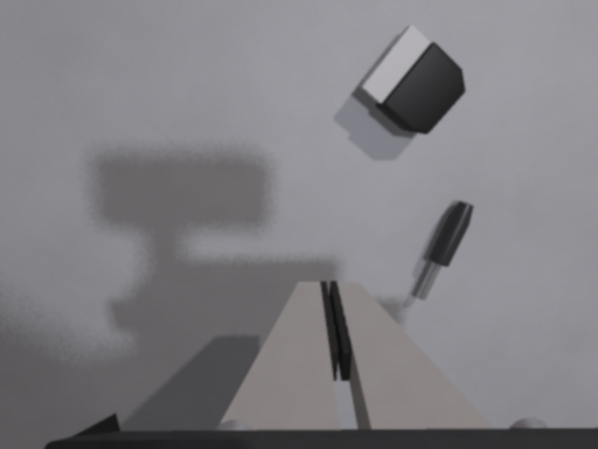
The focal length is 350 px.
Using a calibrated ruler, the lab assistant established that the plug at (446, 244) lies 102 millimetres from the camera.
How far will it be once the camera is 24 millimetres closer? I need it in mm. 78 millimetres
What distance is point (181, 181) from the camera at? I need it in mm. 101 millimetres
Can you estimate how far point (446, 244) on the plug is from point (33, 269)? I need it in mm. 129 millimetres
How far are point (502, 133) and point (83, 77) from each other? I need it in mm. 115 millimetres
